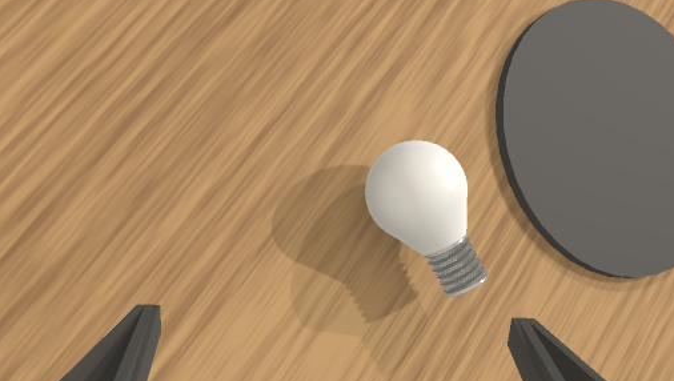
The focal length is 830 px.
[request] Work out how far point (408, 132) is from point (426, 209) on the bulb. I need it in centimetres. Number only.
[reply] 4.1
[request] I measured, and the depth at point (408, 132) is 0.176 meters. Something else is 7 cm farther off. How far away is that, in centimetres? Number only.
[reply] 24.6
